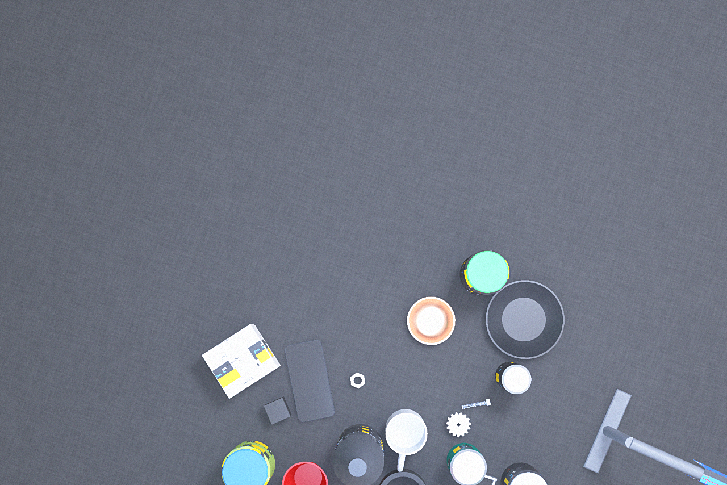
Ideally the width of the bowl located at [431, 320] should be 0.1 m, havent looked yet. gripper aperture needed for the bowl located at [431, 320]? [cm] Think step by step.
Distance from the camera ≈ 235.5 cm
Opposite edges: (407, 320), (454, 320)
Span in the image = 454 - 407 = 47 px
Focal length ≈ 1240 px
Real span = distance from the camera * span in the image / focal length = 235.5 * 47 / 1240 = 8.9 cm
